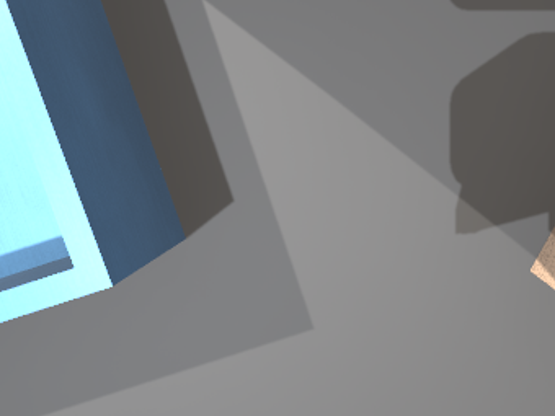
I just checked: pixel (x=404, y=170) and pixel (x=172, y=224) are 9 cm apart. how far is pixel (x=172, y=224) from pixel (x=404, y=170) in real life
9 cm.
